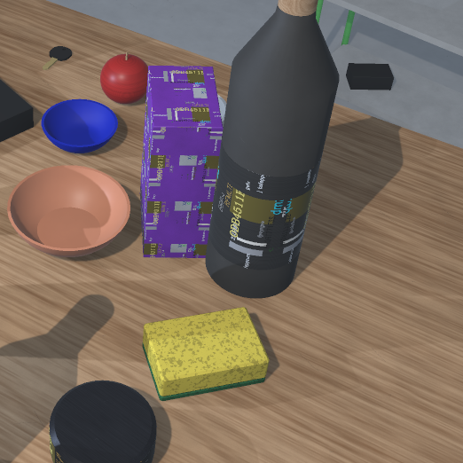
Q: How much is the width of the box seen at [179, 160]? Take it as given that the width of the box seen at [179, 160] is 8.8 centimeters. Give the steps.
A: Actual size ~ 8.8 cm (your figure)
Answer: 8.8 cm
